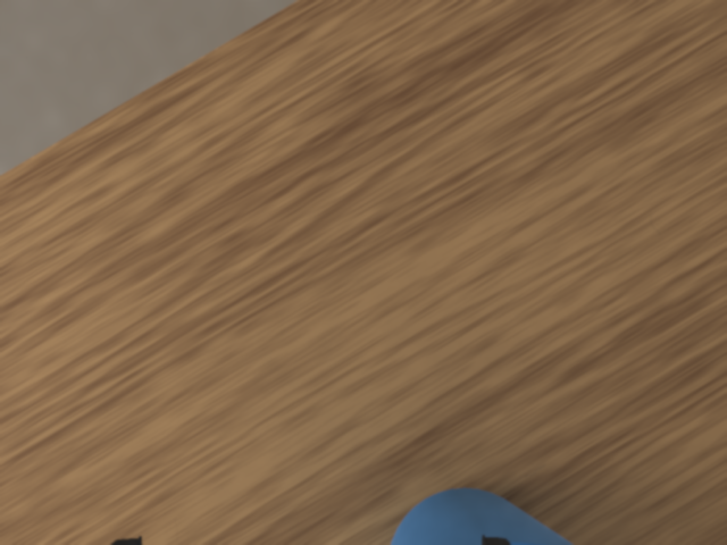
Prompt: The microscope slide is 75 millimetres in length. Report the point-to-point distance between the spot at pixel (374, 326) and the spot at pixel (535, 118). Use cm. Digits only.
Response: 11.3

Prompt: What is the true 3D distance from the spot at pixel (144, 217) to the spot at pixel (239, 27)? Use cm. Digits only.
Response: 53.9

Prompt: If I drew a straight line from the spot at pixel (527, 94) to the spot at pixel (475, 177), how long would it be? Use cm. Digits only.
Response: 4.3

